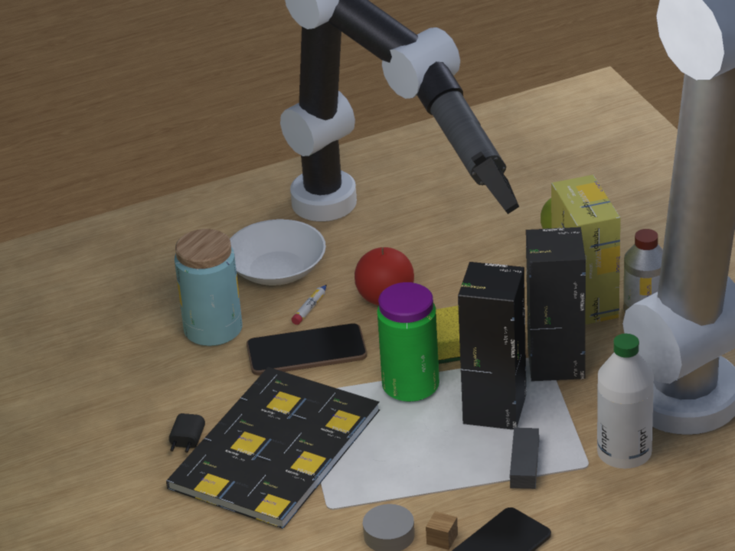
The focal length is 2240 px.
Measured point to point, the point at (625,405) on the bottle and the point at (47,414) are 0.7m apart.
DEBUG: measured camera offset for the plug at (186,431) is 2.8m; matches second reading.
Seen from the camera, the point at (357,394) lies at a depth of 2.9m.
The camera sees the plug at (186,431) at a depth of 2.8m.
